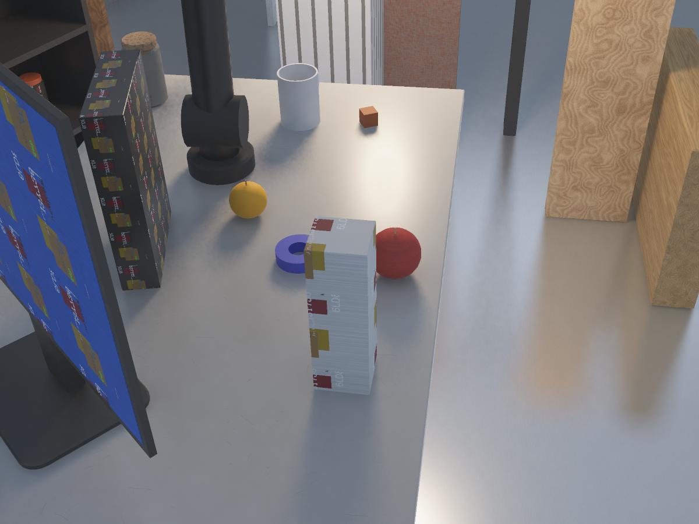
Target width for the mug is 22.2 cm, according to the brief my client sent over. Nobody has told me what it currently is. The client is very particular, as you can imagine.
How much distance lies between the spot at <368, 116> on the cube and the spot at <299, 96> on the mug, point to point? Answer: 13.4 cm
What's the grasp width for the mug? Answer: 7.2 cm
